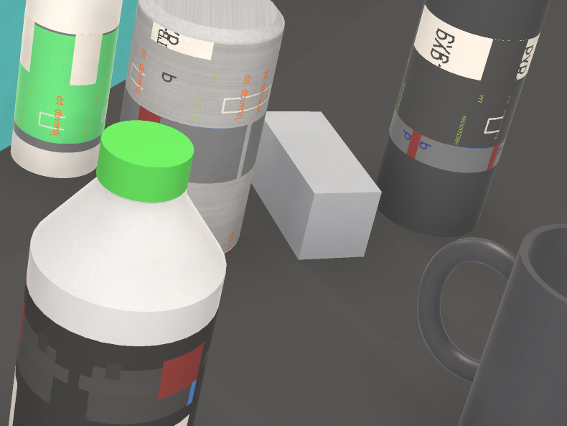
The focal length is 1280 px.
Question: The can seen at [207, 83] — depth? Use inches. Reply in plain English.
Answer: Looks like 22in.

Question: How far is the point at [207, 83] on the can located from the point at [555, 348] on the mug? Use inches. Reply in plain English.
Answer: Roughly 7in in a straight line.

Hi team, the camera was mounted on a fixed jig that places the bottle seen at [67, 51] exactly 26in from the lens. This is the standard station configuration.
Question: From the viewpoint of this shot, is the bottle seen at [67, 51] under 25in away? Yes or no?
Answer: no

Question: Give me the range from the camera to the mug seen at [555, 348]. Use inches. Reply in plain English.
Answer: That's 20in.

